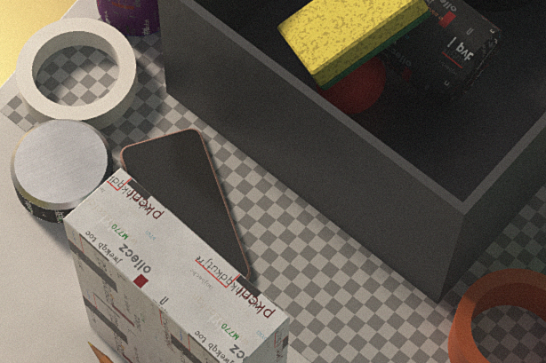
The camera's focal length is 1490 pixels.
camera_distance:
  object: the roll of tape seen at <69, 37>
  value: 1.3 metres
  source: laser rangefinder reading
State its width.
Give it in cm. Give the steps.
Depth ~ 130.0 cm (from the question)
Opposite edges: (16, 65), (137, 78)
Span in pixels = sqrt((137 - 16)**2 + (78 - 65)**2) = 122 px
Real span = depth * span in pixels / focal length = 130.0 * 122 / 1490 = 10.6 cm
